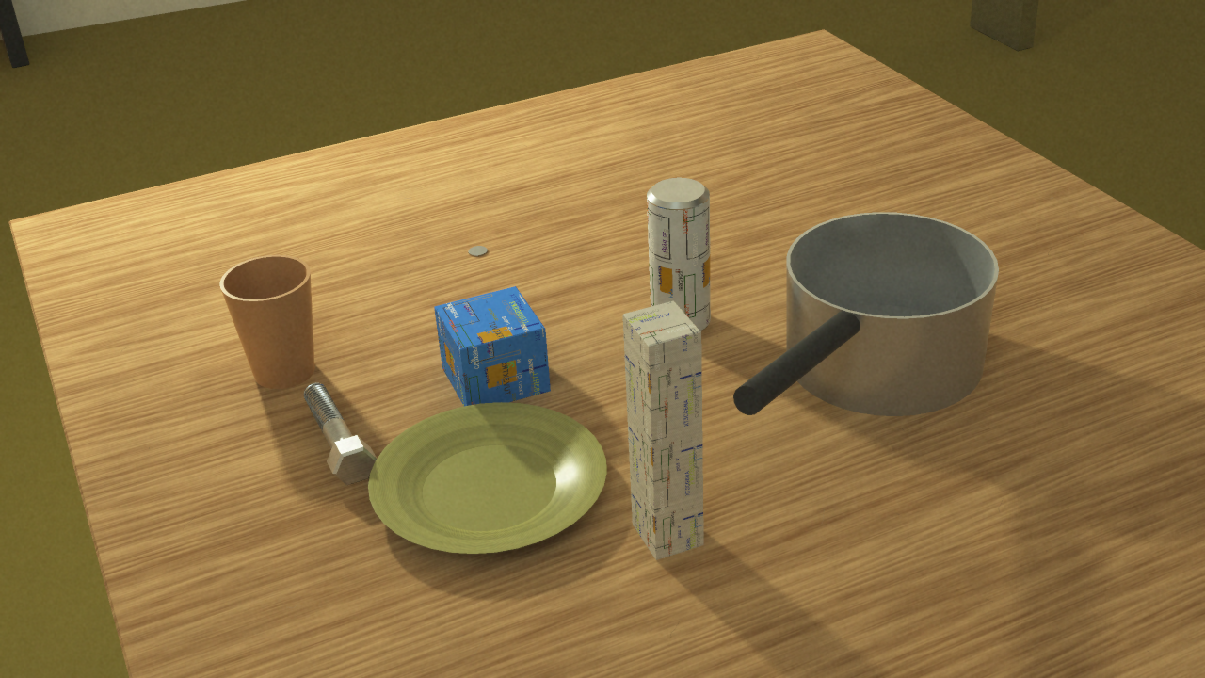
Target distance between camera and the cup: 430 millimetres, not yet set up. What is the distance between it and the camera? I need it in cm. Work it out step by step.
Physical size ~ 11.3 cm
Opposite edges: (257, 257), (303, 381)
Size in pixels = sqrt((303 - 257)**2 + (381 - 257)**2) = 132 px
Focal length ~ 1430 px
Depth = focal length * physical size / size in pixels = 1430 * 11.3 / 132 = 122.4 cm
